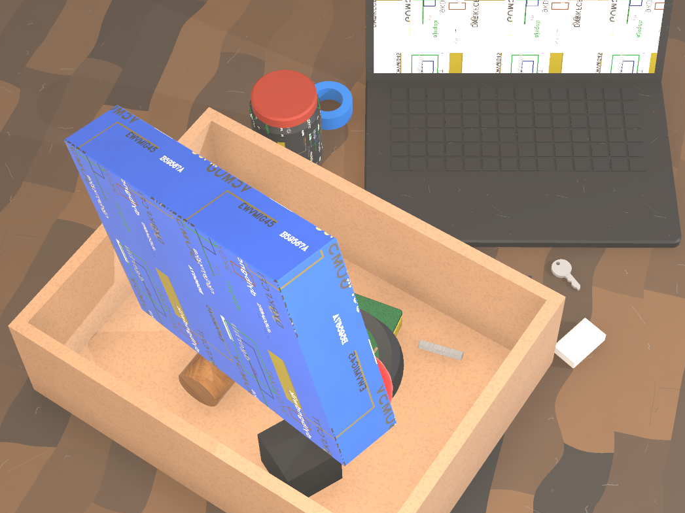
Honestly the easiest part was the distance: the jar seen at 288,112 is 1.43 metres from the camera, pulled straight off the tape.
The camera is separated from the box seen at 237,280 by 1.07 metres.
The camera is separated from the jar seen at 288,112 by 1.43 metres.
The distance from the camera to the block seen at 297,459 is 1.27 metres.
